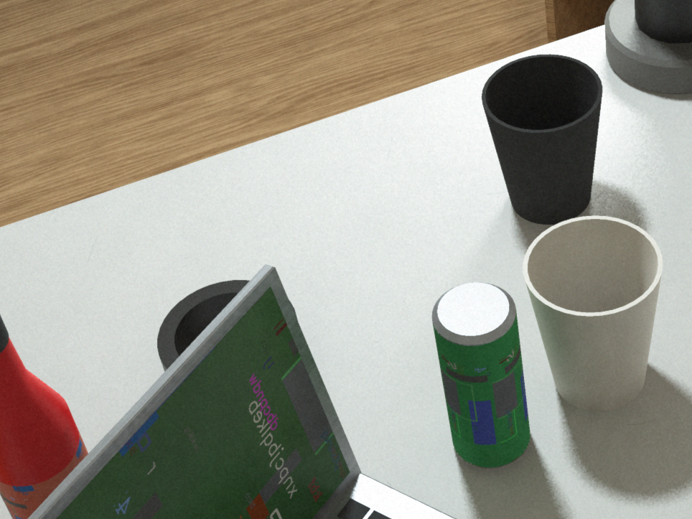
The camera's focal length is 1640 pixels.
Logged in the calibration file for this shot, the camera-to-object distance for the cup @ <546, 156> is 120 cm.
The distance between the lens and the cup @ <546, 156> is 120 cm.
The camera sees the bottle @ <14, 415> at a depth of 98 cm.
